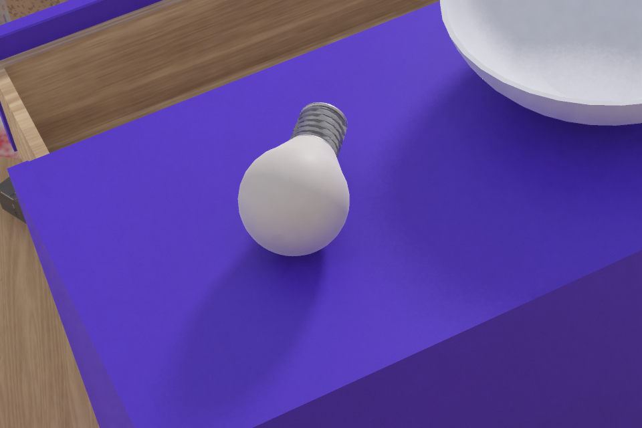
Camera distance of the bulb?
The depth of the bulb is 26.1 in.
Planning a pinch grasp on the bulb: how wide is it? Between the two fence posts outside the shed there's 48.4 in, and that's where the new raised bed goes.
The true width of the bulb is 1.9 in.
